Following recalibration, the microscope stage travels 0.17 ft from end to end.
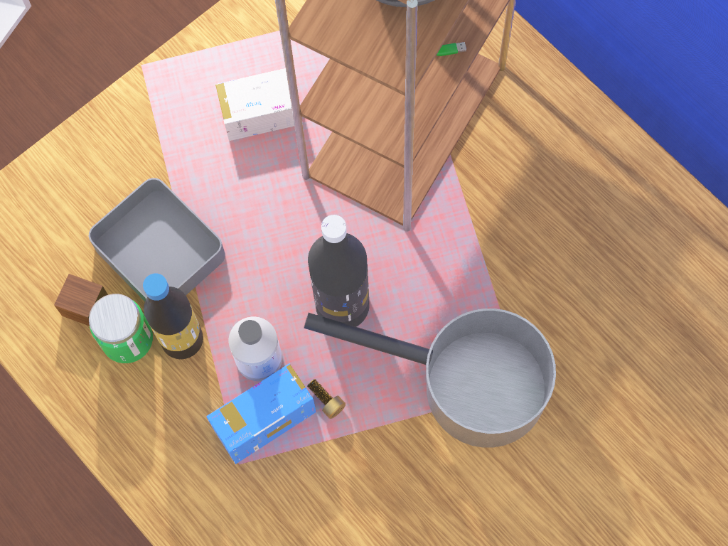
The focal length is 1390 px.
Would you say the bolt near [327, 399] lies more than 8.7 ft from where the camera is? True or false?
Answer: false
